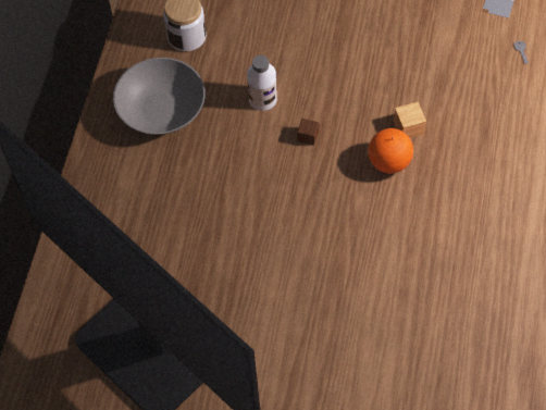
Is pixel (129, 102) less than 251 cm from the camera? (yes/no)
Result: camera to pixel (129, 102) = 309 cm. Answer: no
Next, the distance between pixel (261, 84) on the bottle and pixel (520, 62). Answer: I get 69 cm.
